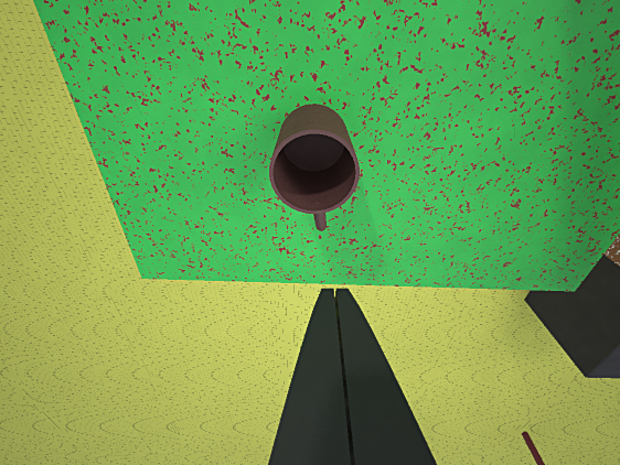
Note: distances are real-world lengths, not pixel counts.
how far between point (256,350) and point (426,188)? approx. 1647 millimetres
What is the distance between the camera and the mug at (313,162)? approx. 298 millimetres
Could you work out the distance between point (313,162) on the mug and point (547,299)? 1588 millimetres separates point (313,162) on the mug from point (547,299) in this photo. 1588 millimetres
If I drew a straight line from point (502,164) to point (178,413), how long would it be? approx. 2715 millimetres
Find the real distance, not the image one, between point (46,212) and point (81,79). approx. 1312 millimetres
